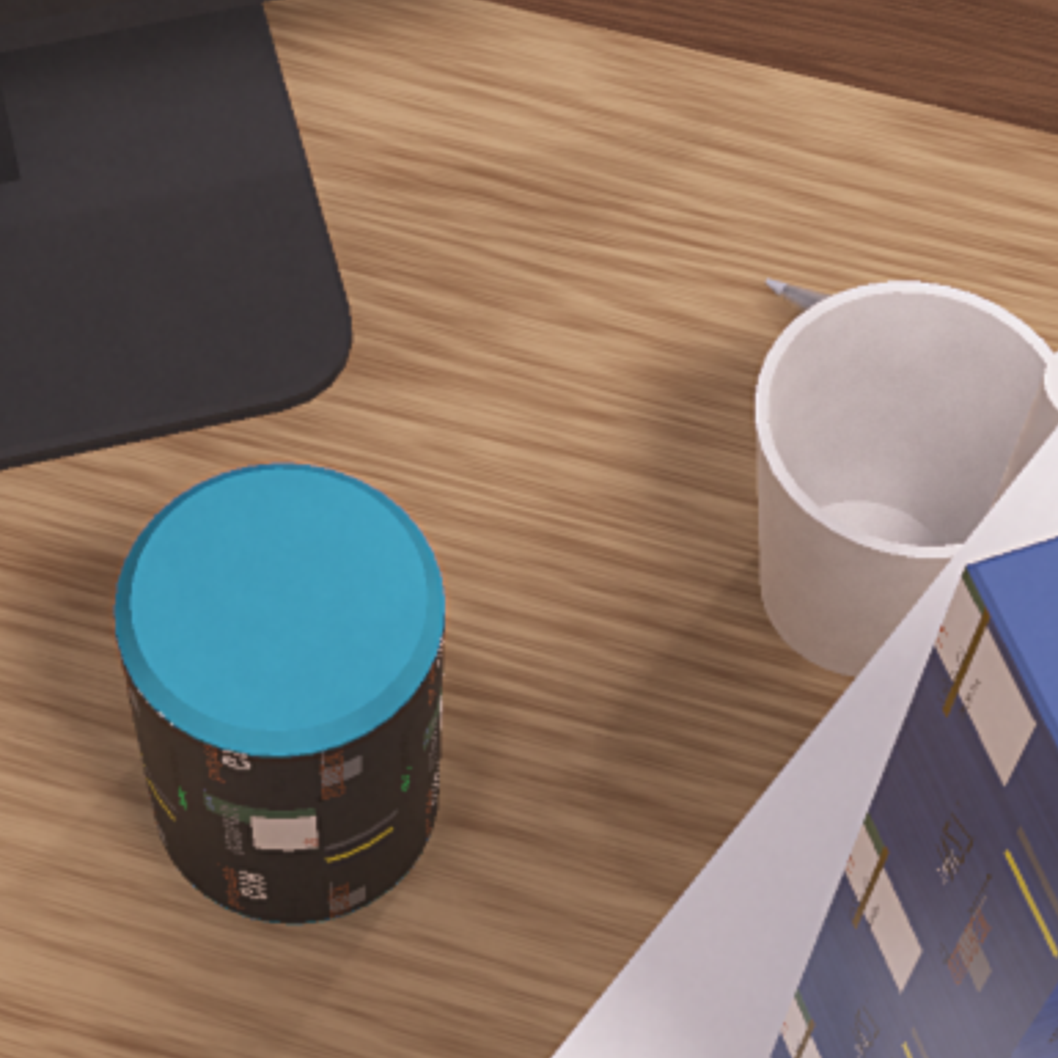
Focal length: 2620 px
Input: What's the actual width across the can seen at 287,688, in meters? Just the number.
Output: 0.07
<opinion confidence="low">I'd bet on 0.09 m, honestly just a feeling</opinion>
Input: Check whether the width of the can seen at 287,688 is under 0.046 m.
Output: Nope.
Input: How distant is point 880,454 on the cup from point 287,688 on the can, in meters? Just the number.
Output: 0.208
